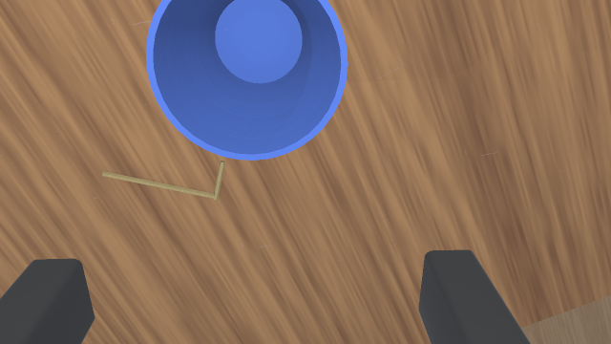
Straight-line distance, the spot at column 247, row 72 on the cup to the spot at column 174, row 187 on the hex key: 4 inches.
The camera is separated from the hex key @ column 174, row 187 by 13 inches.
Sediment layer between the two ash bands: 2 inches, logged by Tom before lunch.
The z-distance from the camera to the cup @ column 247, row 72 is 12 inches.
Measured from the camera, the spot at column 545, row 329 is 52 inches away.
